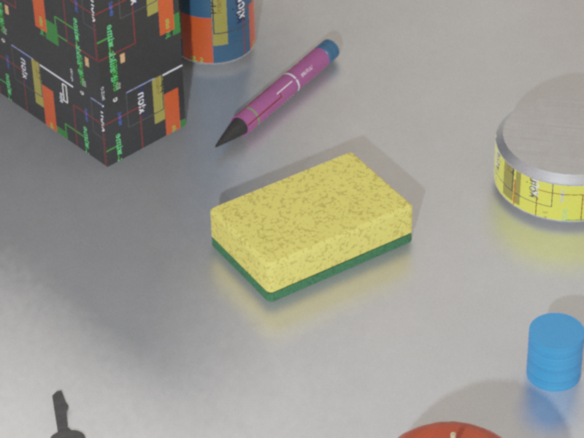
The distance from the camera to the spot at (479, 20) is 143 centimetres.
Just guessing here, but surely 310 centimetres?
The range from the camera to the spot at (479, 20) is 143 centimetres.
